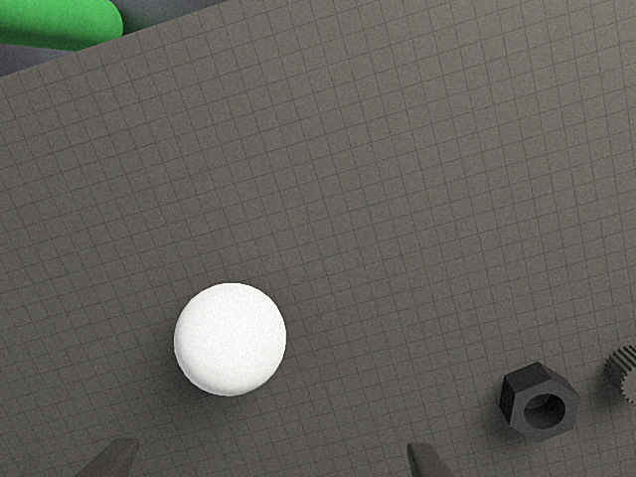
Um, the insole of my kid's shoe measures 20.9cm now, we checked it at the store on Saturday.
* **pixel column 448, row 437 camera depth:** 34.1cm
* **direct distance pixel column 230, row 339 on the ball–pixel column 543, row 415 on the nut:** 20.4cm
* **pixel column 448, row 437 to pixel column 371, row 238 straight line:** 14.6cm
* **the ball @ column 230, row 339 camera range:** 25.8cm
